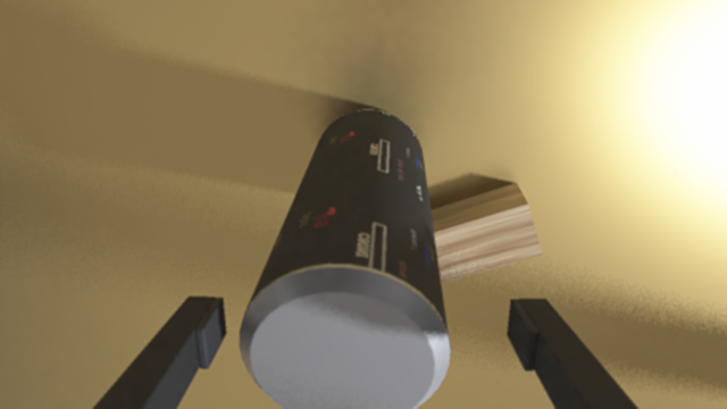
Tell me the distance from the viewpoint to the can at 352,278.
4.1in

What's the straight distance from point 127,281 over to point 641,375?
12.5in

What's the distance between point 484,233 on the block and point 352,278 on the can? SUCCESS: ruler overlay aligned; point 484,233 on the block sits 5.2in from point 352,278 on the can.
5.2in

